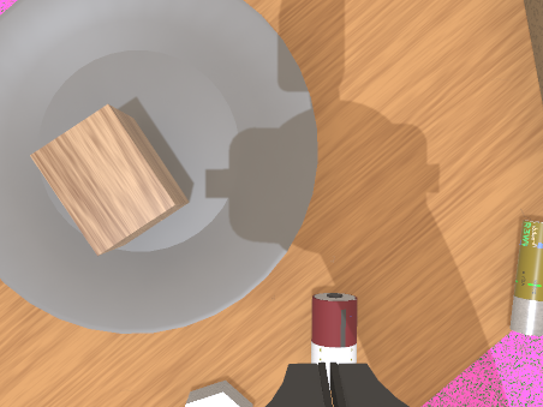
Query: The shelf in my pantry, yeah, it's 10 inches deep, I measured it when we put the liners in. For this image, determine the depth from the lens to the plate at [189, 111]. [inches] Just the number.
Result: 13
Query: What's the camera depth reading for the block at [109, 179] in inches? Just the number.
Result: 11
